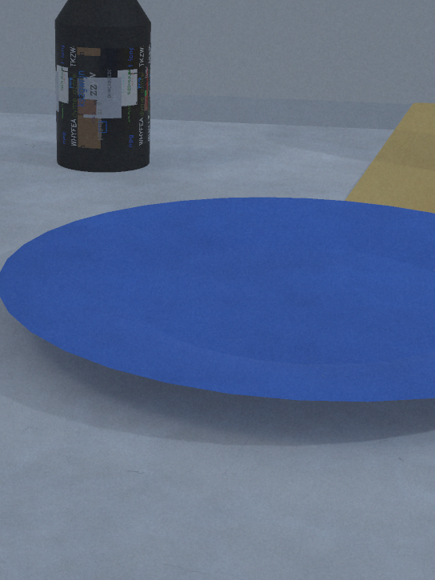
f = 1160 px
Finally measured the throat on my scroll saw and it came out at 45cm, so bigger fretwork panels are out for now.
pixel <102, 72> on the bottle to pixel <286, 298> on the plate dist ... 26.2cm
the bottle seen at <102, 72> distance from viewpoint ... 69.5cm
